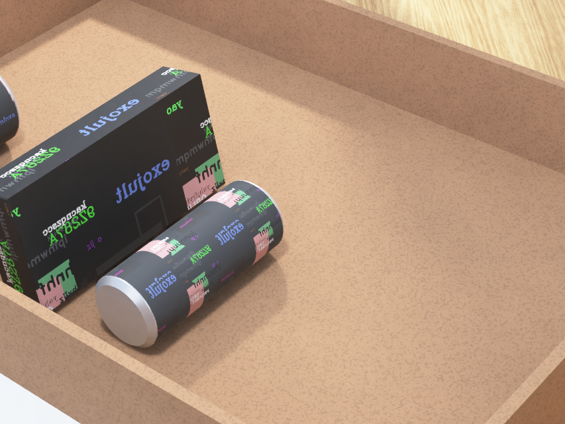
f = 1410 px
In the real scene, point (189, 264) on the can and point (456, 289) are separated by 181mm, point to point.
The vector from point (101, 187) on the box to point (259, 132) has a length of 192mm.
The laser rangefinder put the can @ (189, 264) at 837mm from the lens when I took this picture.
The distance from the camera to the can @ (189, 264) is 837mm.
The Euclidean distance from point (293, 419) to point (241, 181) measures 171mm.
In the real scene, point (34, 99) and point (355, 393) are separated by 391mm, point to point.
